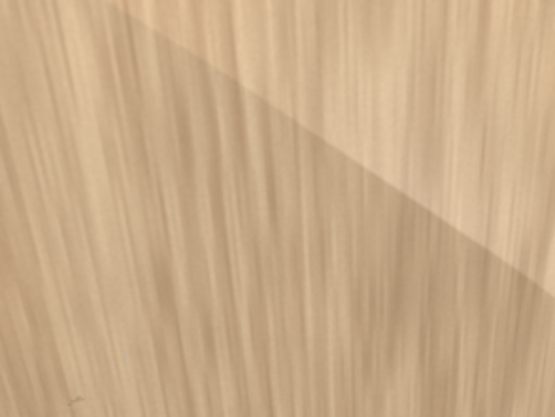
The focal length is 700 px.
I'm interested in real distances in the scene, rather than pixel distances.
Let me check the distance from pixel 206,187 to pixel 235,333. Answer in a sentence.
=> Taking depth into account, pixel 206,187 and pixel 235,333 are 2.5 cm apart.
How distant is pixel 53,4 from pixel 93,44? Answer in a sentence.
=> Between pixel 93,44 and pixel 53,4, the distance is 0.7 cm.
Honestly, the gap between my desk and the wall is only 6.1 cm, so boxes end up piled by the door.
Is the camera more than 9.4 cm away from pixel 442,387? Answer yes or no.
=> yes
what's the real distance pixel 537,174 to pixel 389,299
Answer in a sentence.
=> A string stretched from pixel 537,174 to pixel 389,299 would measure 3 cm.
